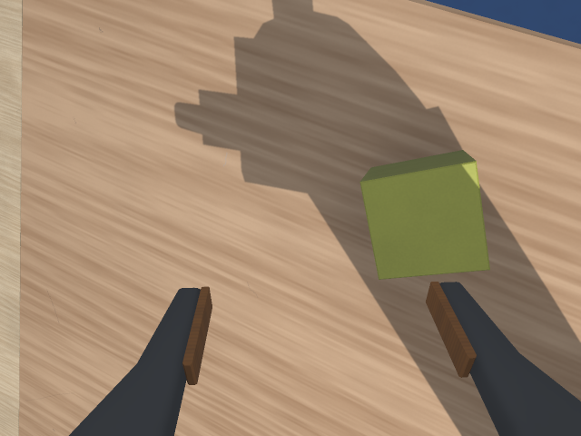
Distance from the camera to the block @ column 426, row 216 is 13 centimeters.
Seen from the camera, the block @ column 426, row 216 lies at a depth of 13 centimeters.
